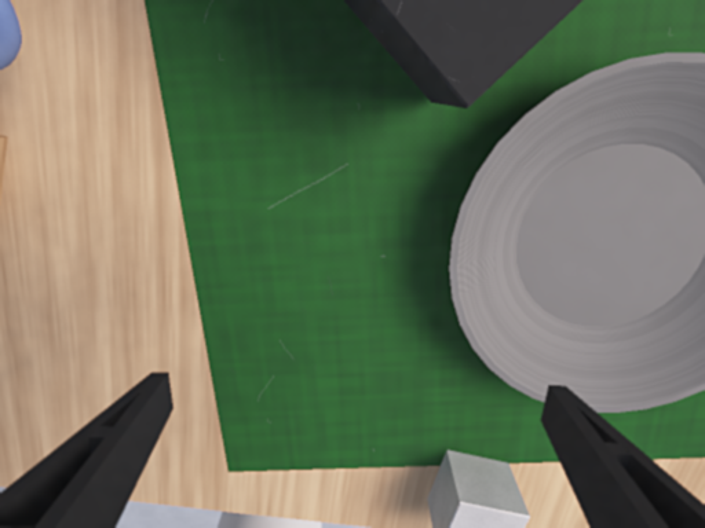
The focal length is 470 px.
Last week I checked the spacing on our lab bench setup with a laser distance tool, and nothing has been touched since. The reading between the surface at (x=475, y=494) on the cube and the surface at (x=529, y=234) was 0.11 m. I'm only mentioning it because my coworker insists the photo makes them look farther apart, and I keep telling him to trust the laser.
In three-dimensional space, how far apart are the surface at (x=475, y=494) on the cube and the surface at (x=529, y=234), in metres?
0.11 m
